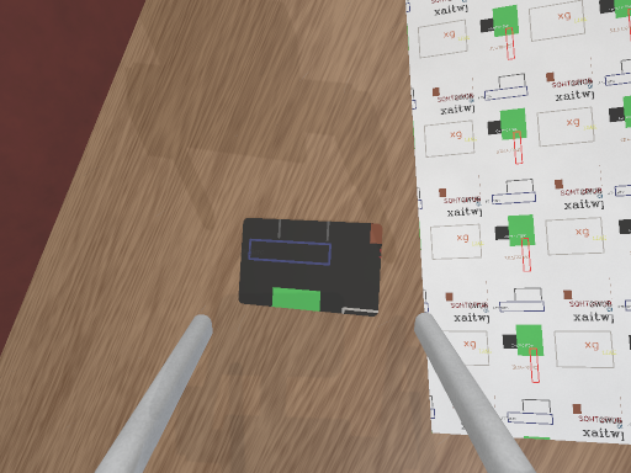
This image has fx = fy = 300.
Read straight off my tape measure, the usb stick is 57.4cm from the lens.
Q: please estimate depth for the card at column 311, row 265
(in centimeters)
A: 18cm
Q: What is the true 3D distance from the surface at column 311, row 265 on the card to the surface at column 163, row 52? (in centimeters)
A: 17.7cm
